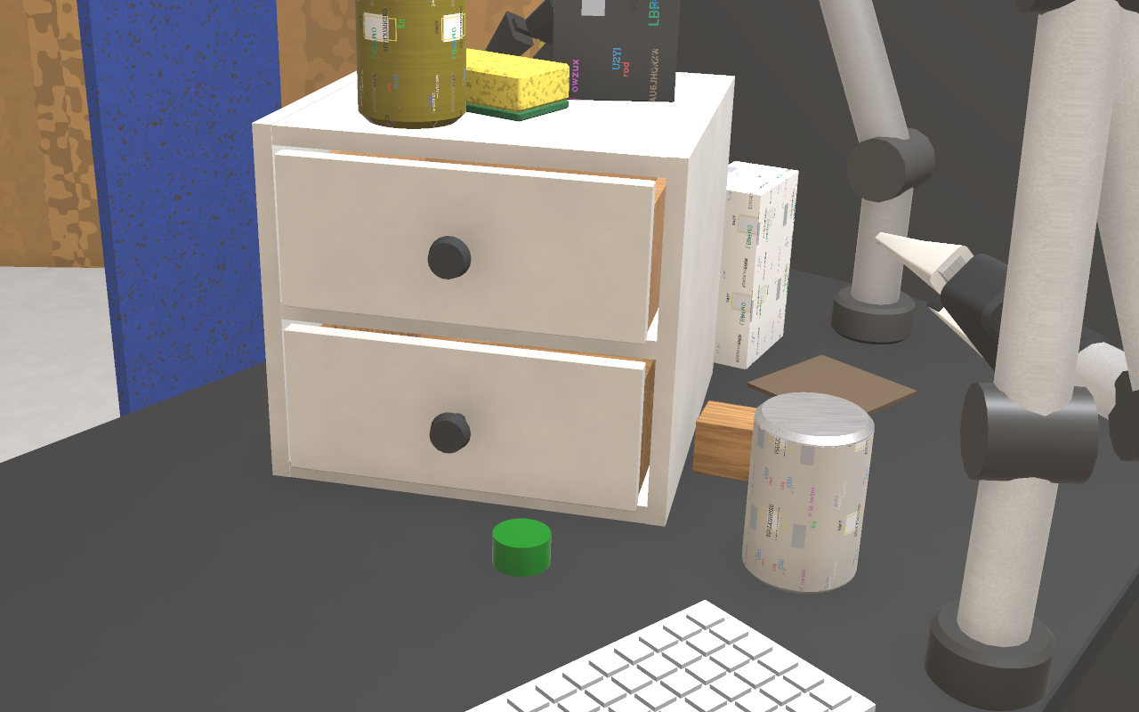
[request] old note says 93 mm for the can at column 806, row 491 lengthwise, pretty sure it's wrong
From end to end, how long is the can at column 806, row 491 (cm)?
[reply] 12.6 cm
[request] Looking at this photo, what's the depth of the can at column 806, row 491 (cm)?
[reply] 82.9 cm
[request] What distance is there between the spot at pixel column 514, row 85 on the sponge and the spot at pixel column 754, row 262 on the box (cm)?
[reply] 33 cm
